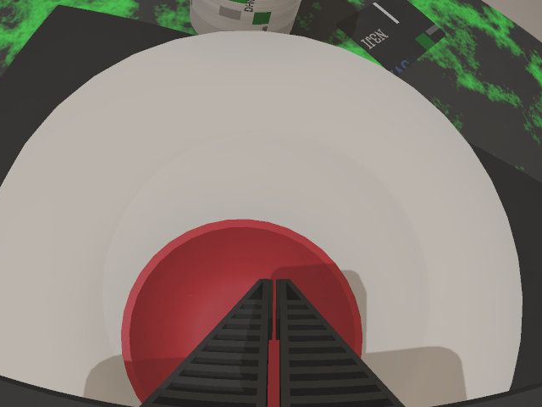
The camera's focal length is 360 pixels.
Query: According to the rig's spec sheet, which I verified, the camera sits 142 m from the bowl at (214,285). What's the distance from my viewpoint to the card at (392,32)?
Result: 226 millimeters
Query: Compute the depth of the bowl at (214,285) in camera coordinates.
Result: About 142 millimeters, going by the photo. Is 142 m a typo?
